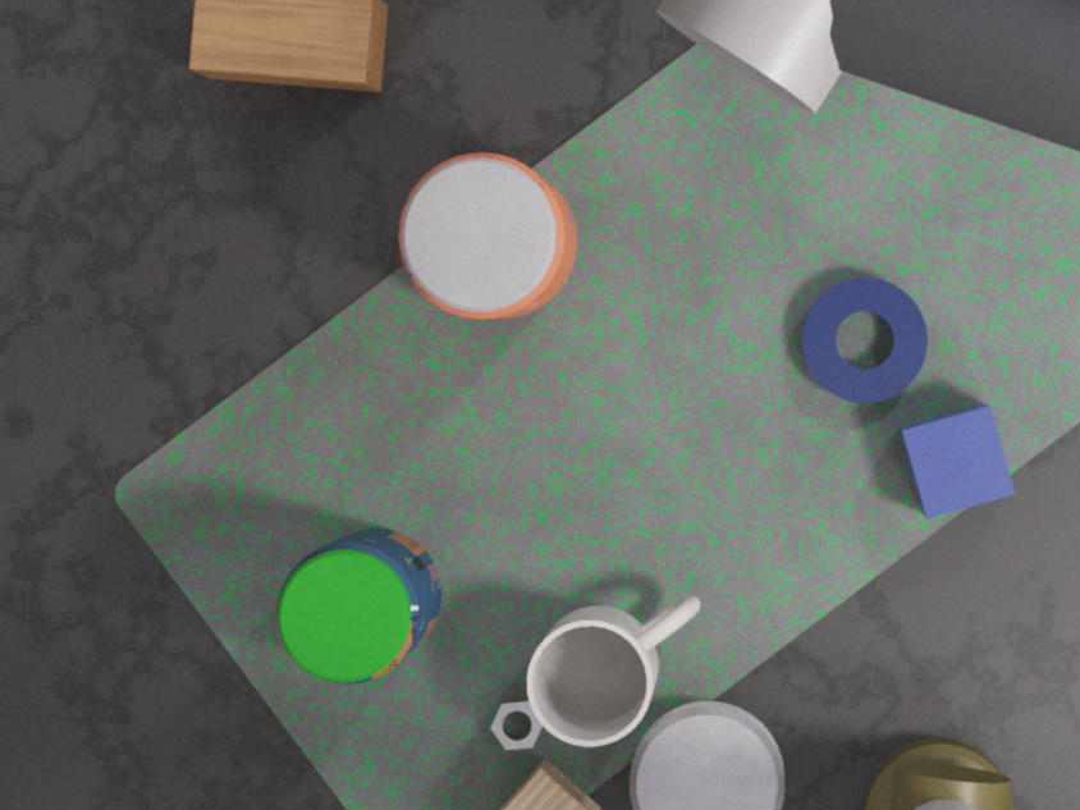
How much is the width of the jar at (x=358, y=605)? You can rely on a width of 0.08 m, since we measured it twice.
0.08 m
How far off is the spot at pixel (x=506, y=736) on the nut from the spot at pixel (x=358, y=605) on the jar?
0.19 m
